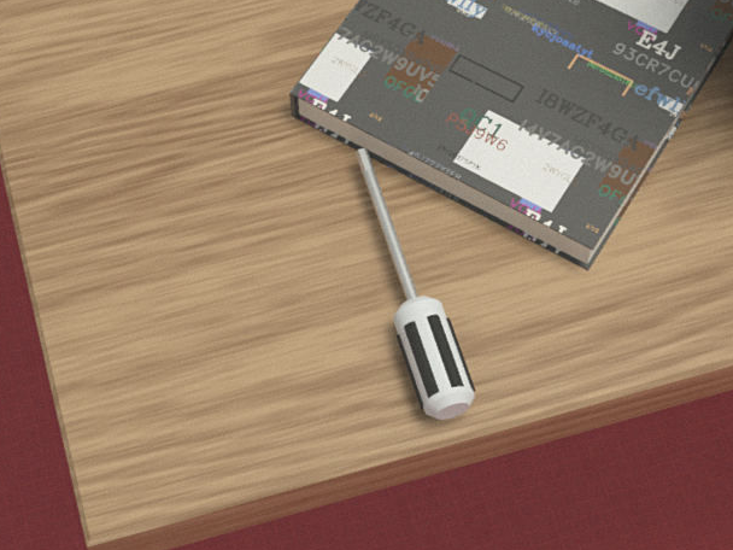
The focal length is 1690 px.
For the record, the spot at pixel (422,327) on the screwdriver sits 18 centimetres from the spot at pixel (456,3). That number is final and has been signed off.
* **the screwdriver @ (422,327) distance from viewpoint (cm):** 76
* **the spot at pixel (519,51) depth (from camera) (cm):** 83
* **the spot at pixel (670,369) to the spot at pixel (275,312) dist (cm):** 18
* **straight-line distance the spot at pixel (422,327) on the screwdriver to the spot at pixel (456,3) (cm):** 18
